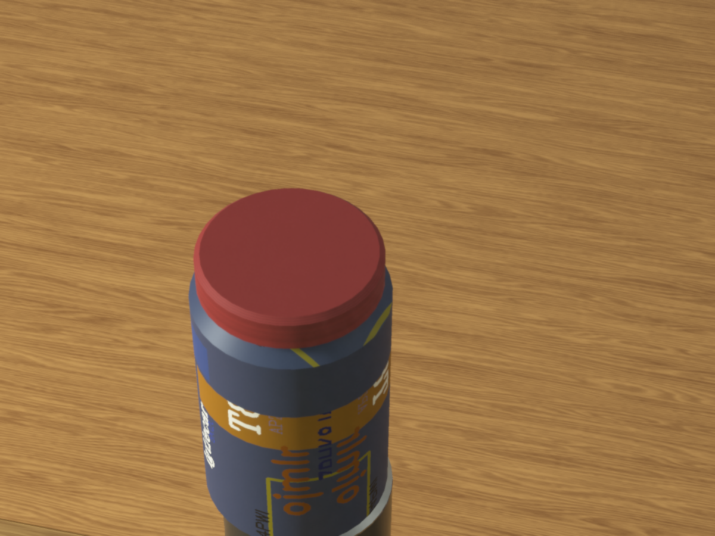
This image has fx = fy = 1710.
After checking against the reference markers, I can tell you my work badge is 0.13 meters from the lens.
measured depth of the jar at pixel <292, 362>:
0.553 meters
